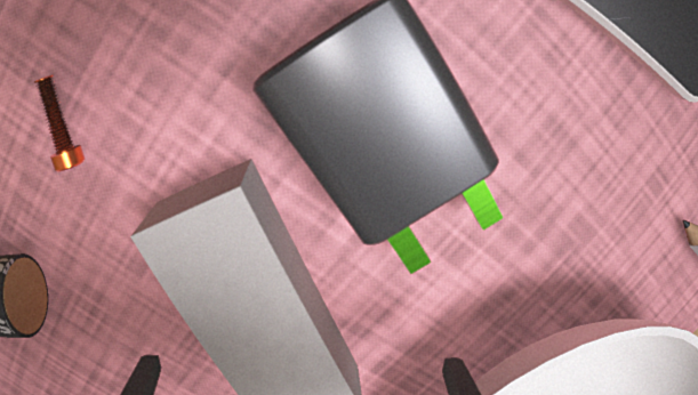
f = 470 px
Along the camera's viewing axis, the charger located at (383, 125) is 9 cm out.
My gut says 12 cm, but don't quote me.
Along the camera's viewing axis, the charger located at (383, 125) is 9 cm out.
